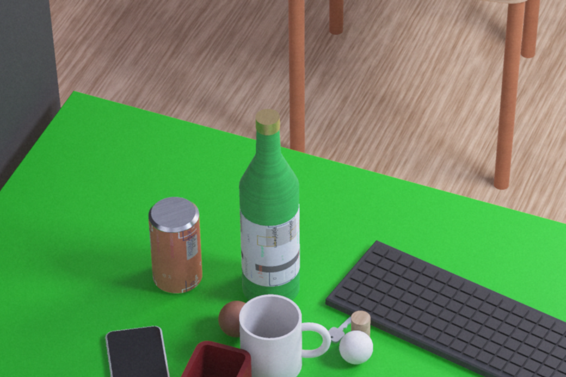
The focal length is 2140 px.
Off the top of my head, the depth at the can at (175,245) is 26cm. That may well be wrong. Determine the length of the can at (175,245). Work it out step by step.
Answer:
Depth ≈ 280.6 cm
Edge pixels: (172, 197), (179, 293)
Size in the image = sqrt((179 - 172)^2 + (293 - 197)^2) = 96 px
Physical size = depth * size in the image / focal length = 280.6 * 96 / 2140 = 12.6 cm
